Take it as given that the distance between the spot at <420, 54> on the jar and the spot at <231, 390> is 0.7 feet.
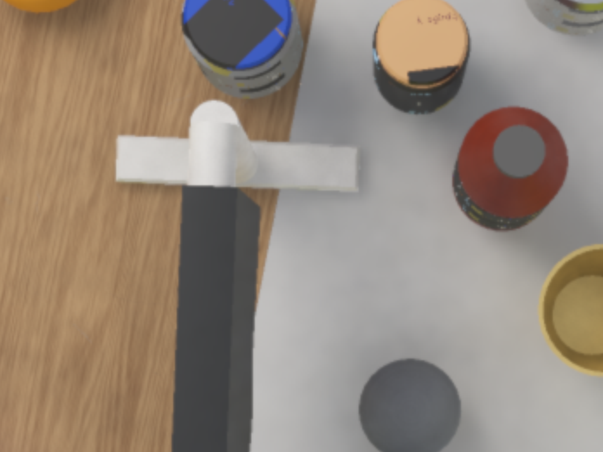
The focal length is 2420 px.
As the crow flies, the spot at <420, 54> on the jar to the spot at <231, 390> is 0.7 feet.
